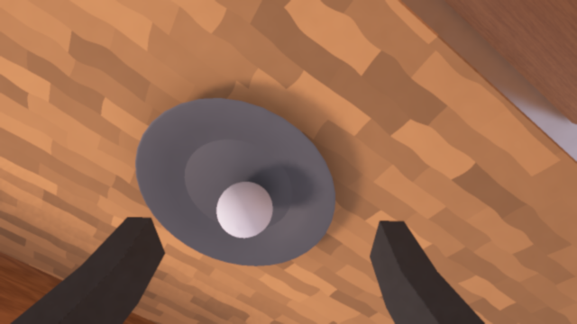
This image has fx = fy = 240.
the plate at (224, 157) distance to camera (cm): 29.9
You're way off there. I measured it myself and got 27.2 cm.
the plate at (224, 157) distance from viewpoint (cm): 27.2
